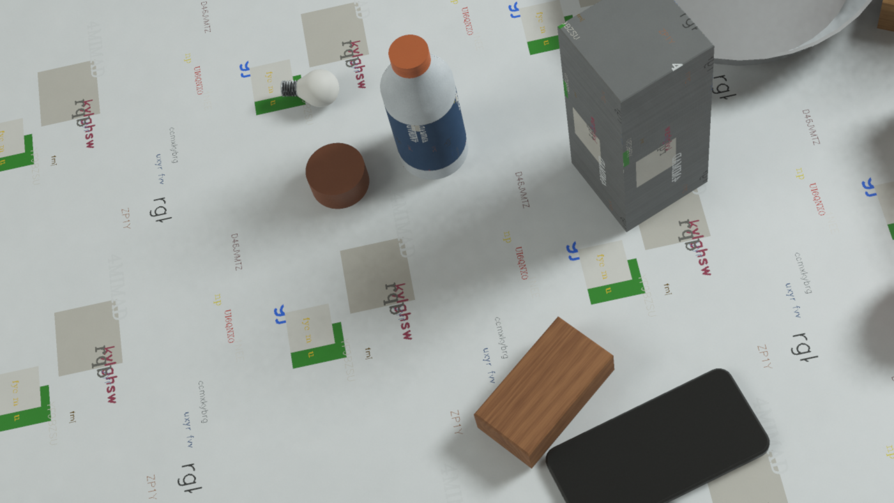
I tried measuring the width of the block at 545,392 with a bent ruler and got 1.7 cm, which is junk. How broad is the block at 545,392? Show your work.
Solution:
Distance ≈ 116.0 cm
Edges: (515, 366), (575, 416)
Size in pixels = sqrt((575 - 515)^2 + (416 - 366)^2) = 78 px
Focal length ≈ 1580 px
Physical size = distance * size in pixels / focal length = 116.0 * 78 / 1580 = 5.7 cm
